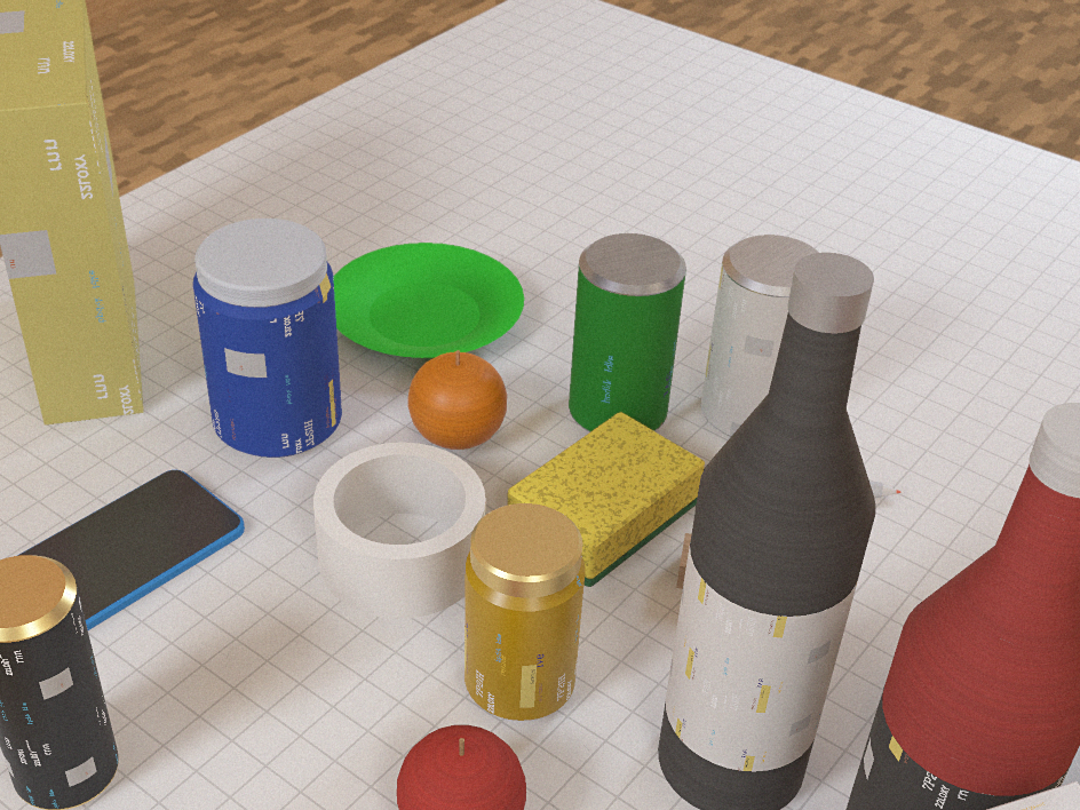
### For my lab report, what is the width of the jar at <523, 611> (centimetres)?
5.8

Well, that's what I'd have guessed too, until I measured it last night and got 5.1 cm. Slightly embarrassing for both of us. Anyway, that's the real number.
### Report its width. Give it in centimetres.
5.1

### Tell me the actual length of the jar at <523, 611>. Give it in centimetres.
10.3

